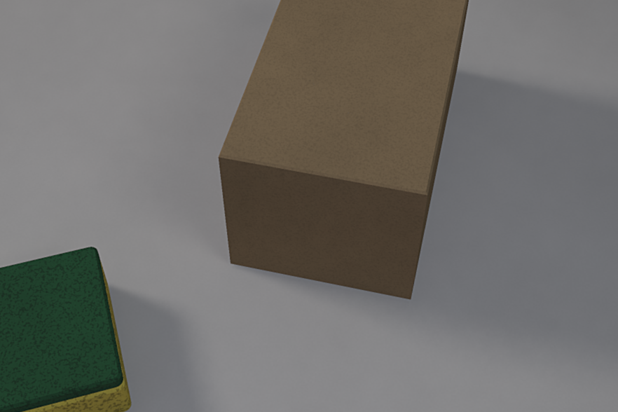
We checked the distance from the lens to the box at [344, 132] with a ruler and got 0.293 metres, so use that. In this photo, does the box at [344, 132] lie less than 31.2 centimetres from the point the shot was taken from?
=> yes
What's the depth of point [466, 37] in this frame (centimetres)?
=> about 40.9 centimetres
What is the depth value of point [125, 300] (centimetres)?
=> about 32.4 centimetres
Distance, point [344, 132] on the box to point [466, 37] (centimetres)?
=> about 13.9 centimetres
